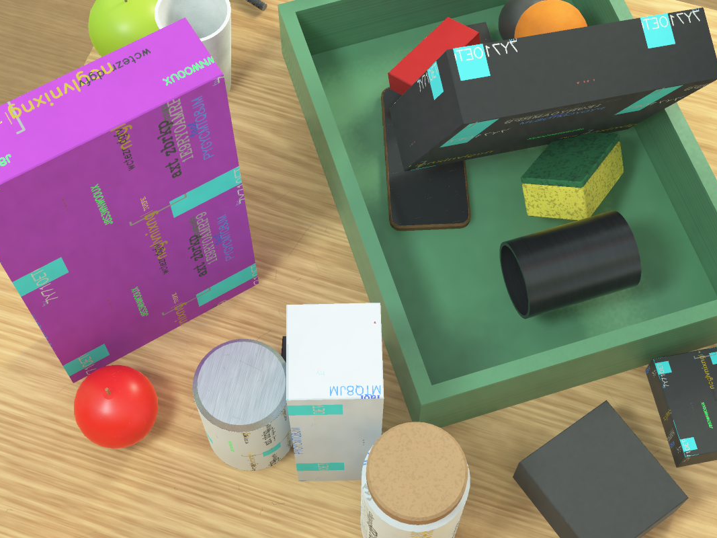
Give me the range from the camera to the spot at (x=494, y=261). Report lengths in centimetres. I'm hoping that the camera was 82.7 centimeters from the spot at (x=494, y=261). 106.1
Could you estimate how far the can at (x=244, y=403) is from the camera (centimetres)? 89.1
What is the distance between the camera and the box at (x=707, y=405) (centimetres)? 97.8
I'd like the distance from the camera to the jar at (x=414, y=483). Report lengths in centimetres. 82.1
